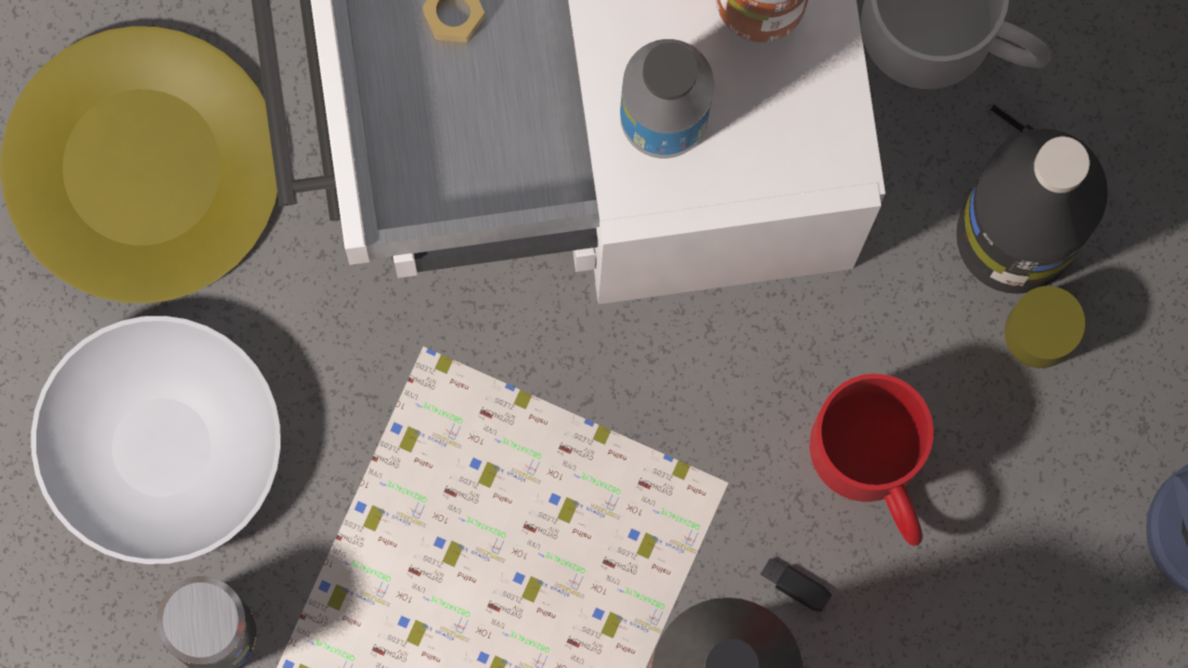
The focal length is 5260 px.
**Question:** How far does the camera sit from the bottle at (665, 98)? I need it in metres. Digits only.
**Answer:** 2.89

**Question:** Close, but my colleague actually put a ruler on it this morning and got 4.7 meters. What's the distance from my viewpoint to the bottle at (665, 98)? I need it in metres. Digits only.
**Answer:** 4.7

